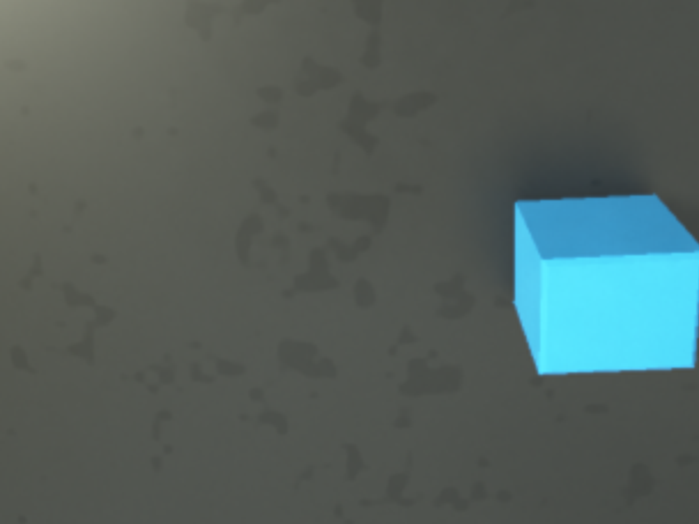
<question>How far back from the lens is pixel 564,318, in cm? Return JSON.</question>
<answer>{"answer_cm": 14.9}</answer>
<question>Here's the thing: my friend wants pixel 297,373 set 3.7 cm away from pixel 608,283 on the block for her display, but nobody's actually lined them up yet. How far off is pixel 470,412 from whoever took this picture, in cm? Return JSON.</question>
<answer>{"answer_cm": 19}</answer>
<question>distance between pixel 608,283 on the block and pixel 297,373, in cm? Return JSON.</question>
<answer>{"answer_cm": 6.8}</answer>
